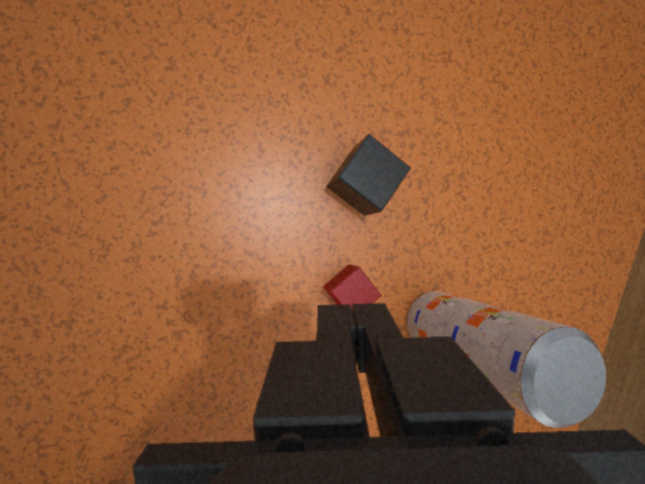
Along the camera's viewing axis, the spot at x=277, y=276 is 0.27 meters out.
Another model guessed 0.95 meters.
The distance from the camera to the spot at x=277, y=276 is 0.27 meters.
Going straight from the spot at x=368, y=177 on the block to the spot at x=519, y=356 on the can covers 0.146 meters.
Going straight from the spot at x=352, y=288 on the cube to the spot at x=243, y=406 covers 0.131 meters.
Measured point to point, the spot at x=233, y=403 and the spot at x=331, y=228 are 0.163 meters apart.
